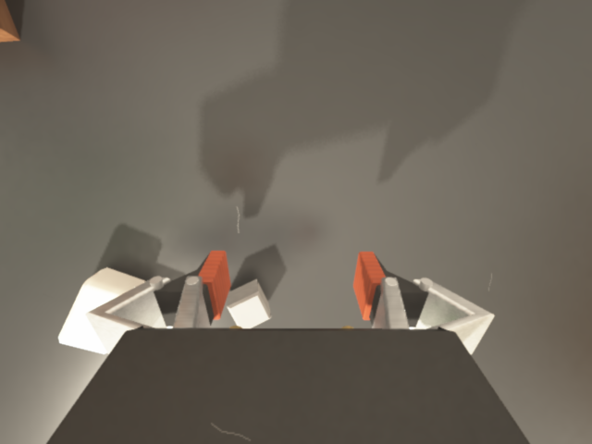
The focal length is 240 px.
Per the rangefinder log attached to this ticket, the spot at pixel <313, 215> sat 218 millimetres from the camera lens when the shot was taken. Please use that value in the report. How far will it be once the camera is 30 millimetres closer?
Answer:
It works out to 188 millimetres.
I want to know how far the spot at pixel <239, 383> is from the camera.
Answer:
The camera is 73 millimetres from the spot at pixel <239, 383>.
